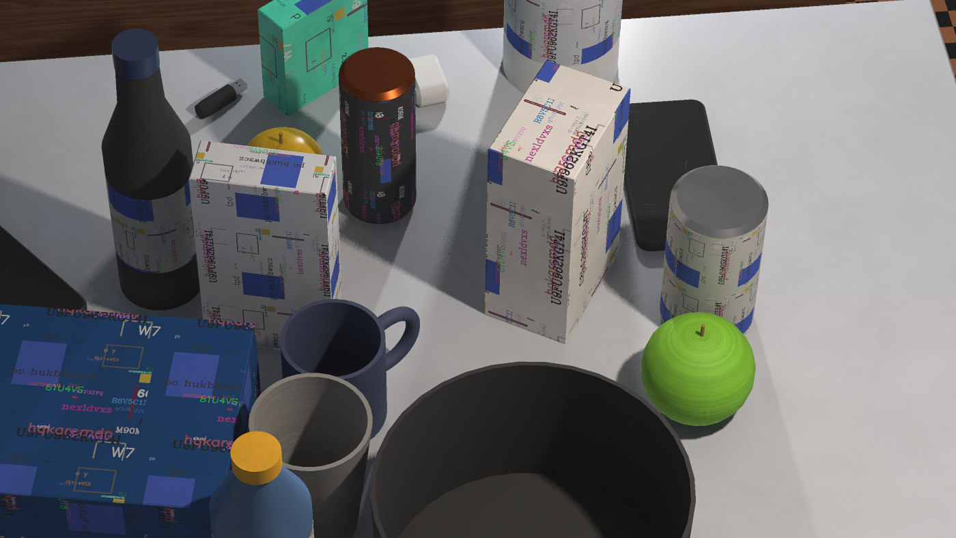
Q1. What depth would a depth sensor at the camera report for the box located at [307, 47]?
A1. approximately 2 metres

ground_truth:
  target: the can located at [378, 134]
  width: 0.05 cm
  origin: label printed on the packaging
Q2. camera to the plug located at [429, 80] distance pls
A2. approximately 2.03 metres

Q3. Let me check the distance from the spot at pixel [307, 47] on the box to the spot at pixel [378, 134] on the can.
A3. approximately 0.14 metres

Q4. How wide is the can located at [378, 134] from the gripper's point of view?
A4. That 0.05 cm doesn't fit this picture. I'd estimate 0.05 metres.

